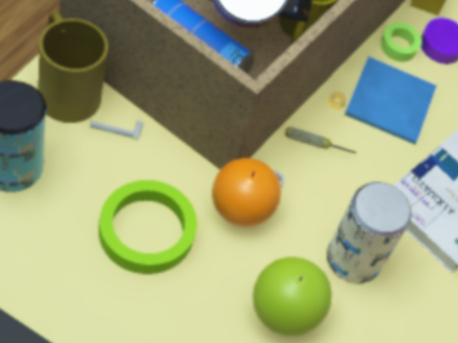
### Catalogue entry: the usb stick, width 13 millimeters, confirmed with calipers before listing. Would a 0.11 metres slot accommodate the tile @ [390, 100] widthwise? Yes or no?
Yes

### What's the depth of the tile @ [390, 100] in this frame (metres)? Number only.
1.38

